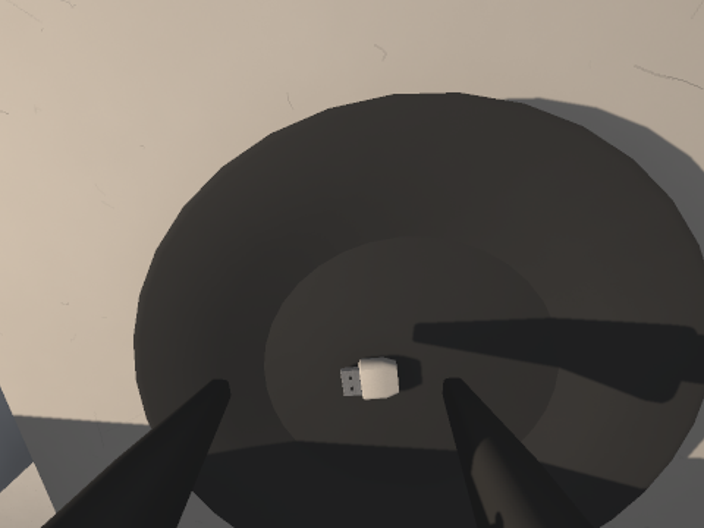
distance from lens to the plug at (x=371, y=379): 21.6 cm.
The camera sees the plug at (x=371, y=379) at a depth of 21.6 cm.
